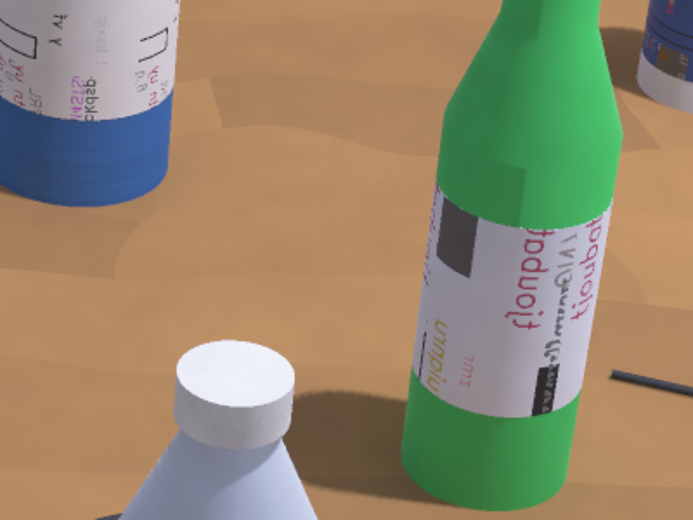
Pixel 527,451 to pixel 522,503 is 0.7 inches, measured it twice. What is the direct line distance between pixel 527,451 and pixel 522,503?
0.7 inches
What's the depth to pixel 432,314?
30.7 inches
